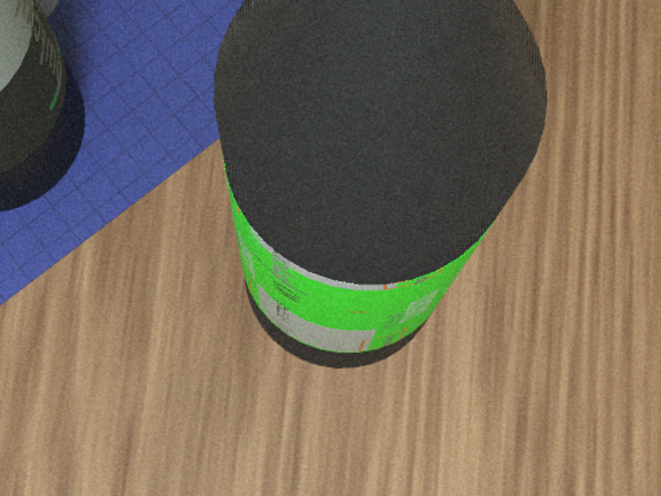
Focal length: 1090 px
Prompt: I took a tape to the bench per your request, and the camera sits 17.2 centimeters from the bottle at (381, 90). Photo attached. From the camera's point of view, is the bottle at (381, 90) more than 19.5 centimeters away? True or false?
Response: False.

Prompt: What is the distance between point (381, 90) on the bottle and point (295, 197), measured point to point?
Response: Straight line: 3.4 centimeters.

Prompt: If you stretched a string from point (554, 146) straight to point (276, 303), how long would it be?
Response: Straight line: 13.7 centimeters.

